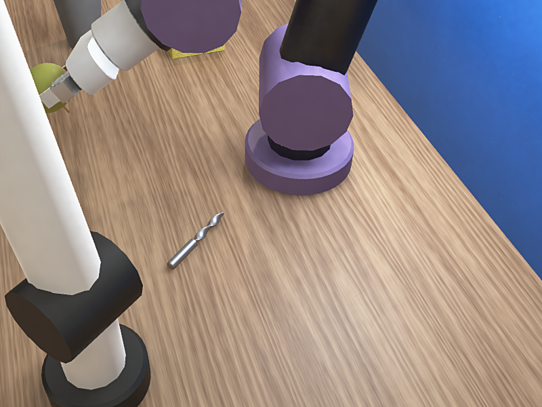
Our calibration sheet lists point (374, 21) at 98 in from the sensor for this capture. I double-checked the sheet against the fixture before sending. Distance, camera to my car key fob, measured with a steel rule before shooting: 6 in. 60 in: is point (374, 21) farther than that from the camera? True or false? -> True
